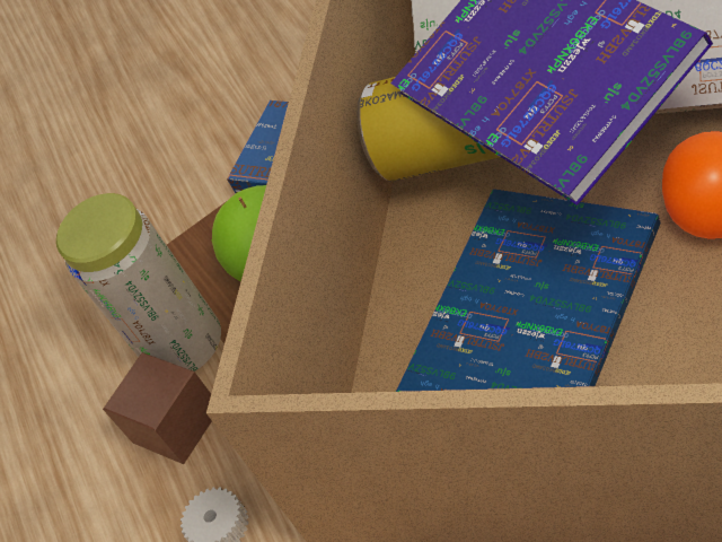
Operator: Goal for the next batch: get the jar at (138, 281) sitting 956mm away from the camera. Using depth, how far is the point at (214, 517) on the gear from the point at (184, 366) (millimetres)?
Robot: 129mm
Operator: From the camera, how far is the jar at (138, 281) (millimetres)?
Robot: 968mm
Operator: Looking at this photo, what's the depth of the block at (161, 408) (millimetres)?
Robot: 979mm
